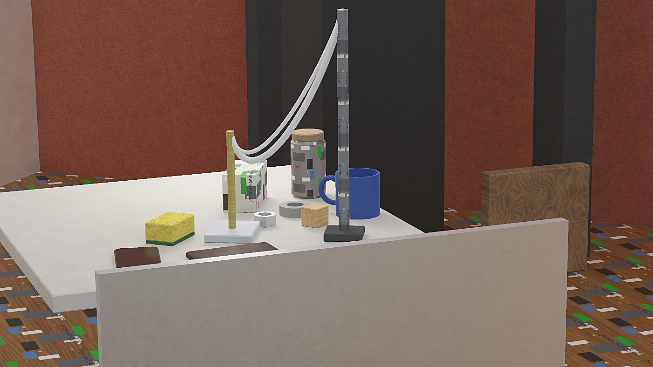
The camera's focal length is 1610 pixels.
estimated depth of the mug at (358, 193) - 299 centimetres
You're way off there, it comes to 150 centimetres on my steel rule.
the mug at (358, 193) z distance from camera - 150 centimetres
